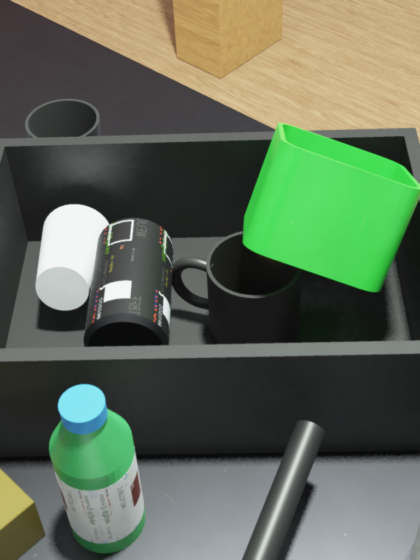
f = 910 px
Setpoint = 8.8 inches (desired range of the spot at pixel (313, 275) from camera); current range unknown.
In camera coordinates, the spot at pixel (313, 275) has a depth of 33.4 inches.
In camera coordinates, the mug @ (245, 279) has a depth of 31.9 inches.
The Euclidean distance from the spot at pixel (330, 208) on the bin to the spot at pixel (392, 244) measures 2.2 inches.
